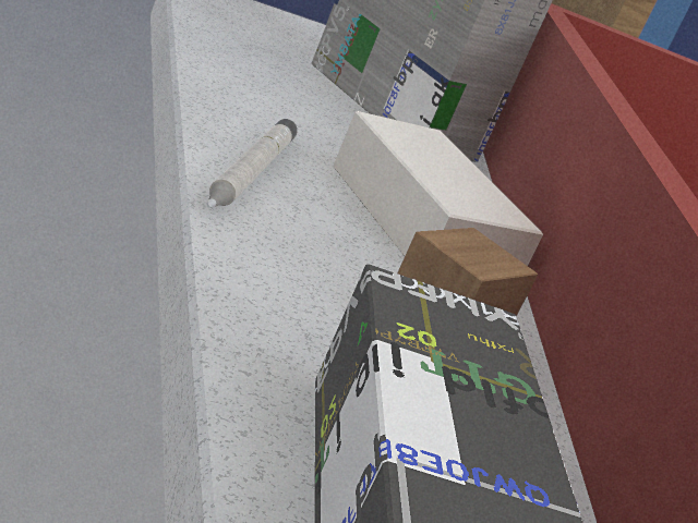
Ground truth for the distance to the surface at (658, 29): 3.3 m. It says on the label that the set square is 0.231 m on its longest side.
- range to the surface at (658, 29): 3.3 m.
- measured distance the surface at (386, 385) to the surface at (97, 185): 2.125 m.
